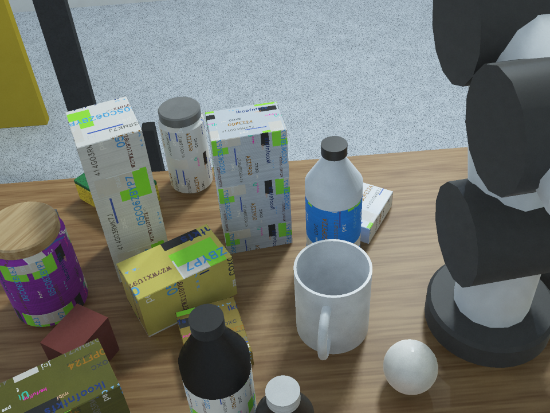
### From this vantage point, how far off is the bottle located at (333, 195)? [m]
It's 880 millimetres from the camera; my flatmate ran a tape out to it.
0.88 metres

